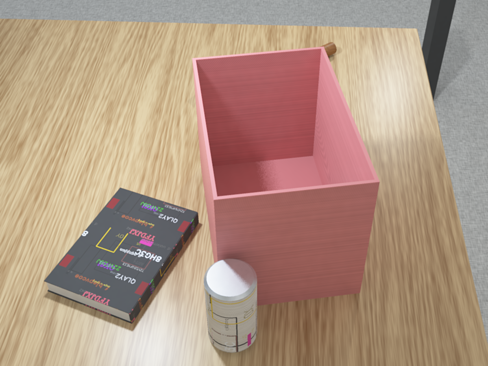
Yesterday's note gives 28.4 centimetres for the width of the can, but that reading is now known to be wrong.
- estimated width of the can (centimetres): 6.4
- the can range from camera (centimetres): 80.4
